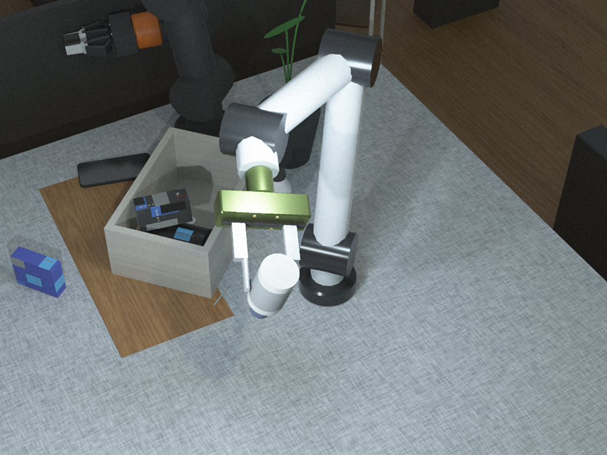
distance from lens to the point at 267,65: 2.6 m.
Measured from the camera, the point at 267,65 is 2.6 m away.
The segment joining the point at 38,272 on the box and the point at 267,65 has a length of 0.9 m.
